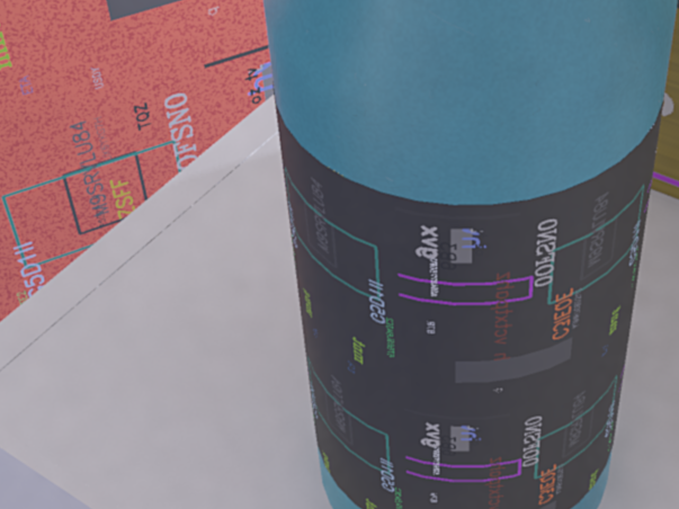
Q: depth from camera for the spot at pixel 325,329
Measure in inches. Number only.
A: 10
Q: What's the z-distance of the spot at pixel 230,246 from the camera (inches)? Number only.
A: 14.6
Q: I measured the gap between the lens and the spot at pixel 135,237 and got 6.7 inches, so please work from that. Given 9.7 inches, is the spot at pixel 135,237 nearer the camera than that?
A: Yes
